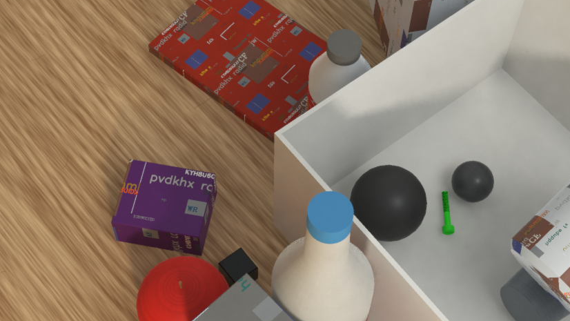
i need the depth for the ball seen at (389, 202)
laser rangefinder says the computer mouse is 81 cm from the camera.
94.7 cm from the camera.
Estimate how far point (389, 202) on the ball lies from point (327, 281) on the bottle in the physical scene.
I'd say 22.4 cm.
